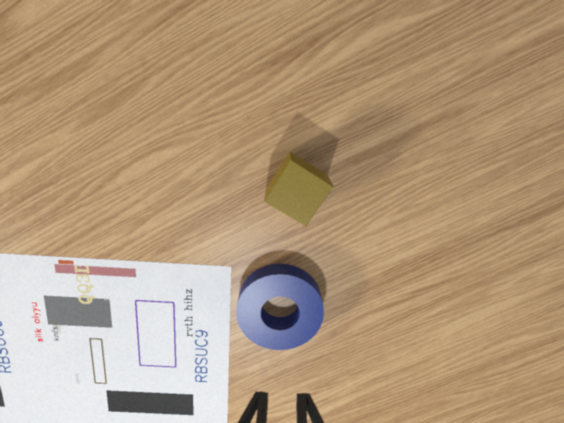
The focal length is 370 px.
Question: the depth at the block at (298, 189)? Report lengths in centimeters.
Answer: Roughly 24.9 cm.

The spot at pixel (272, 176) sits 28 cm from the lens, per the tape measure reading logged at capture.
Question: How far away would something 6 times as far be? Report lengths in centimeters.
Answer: 168 cm.

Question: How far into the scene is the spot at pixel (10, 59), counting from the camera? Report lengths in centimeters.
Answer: Roughly 25.3 cm.

